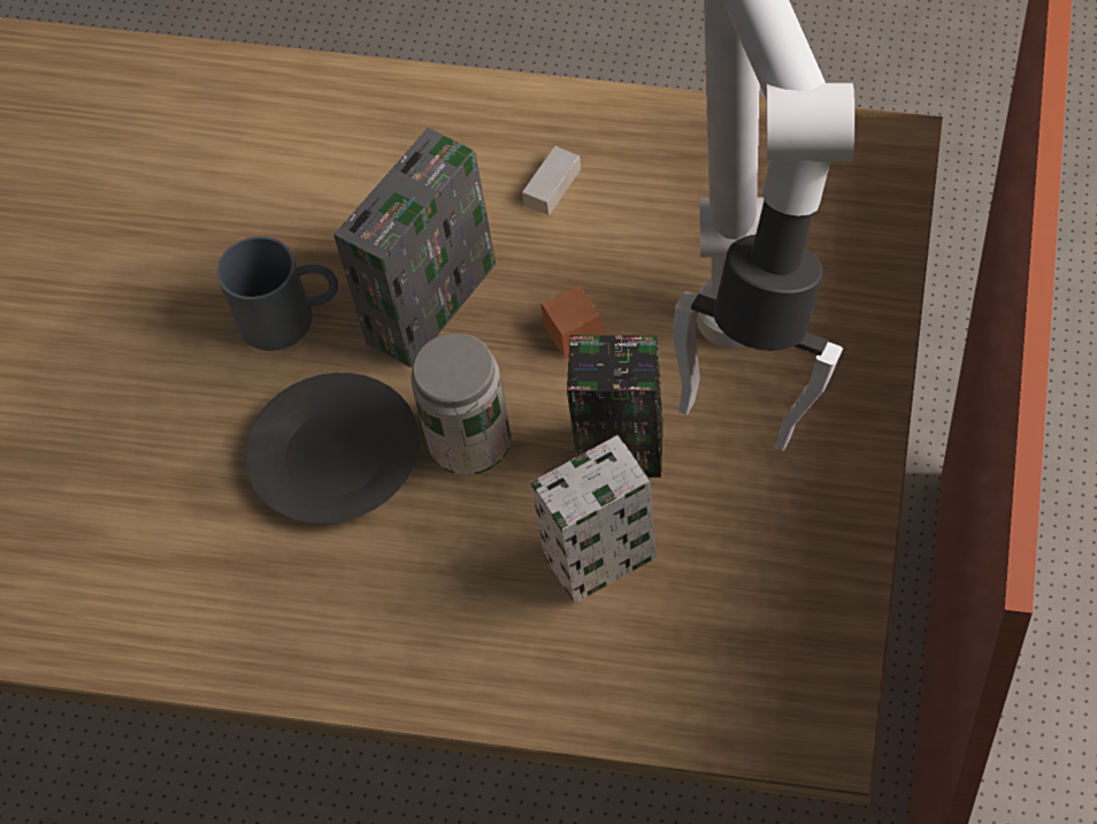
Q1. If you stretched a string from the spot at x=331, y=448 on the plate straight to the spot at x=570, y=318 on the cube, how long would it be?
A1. about 0.28 m

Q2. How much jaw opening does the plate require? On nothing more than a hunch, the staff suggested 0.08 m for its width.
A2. about 0.18 m

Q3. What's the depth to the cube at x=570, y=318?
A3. about 2.01 m

